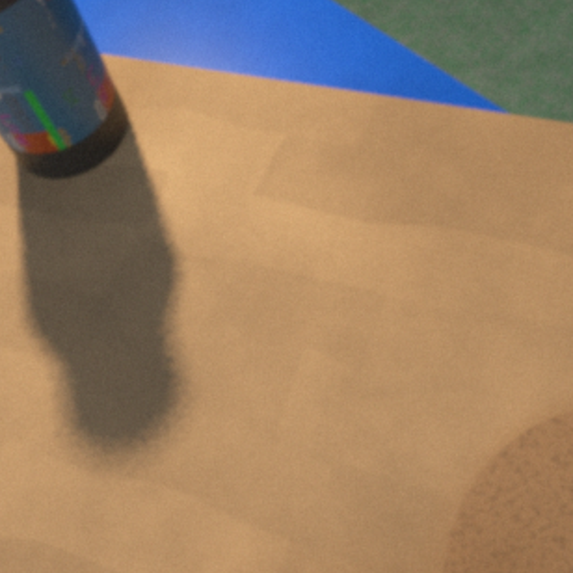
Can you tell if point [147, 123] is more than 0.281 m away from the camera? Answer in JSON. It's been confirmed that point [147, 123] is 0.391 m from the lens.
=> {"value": true}
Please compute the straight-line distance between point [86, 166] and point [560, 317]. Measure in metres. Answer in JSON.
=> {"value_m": 0.234}
